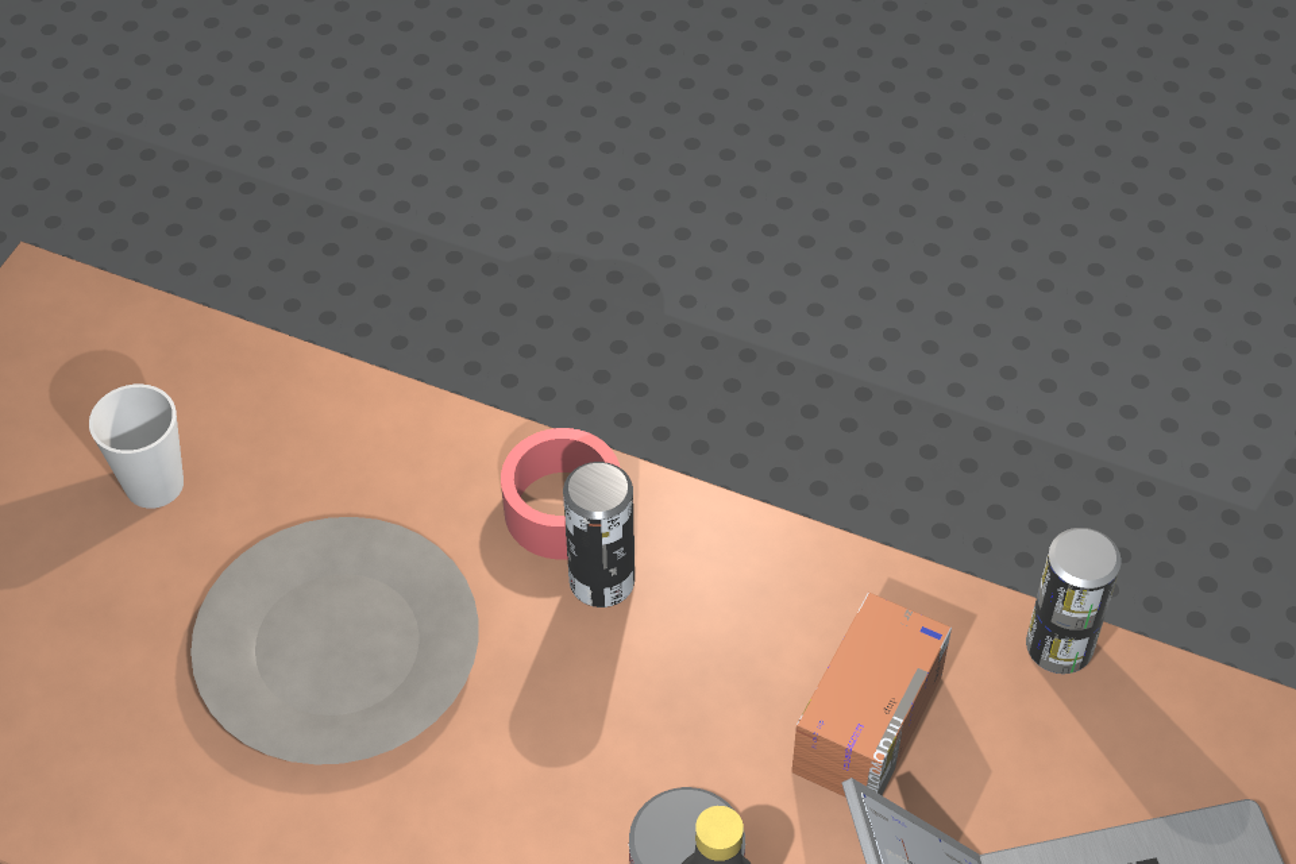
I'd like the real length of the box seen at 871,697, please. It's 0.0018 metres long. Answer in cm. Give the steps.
0.0018 metres can't be right, so I'll go by the picture.
Distance from the camera ≈ 162.6 cm
Endpoints: (825, 787), (914, 611)
Size in the image = sqrt((914 - 825)^2 + (787 - 611)^2) = 197 px
Focal length ≈ 2160 px
Real size = distance from the camera * size in the image / focal length = 162.6 * 197 / 2160 = 14.8 cm
